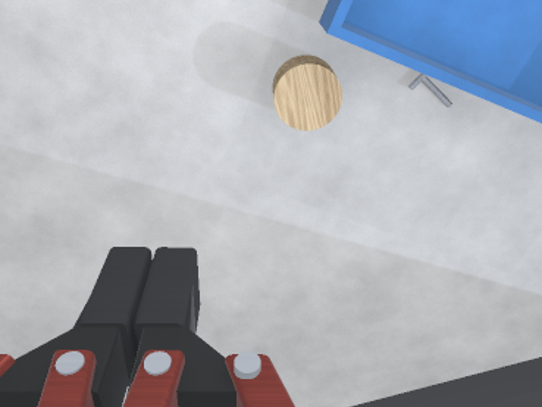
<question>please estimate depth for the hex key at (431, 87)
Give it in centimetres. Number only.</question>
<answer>35.6</answer>
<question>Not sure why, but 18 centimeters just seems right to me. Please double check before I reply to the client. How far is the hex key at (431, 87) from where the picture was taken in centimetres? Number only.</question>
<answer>35.6</answer>
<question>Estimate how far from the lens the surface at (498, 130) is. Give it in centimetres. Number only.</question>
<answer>37.9</answer>
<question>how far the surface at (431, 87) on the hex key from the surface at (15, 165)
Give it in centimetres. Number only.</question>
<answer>32.1</answer>
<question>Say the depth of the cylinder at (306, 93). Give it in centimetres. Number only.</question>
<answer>33.3</answer>
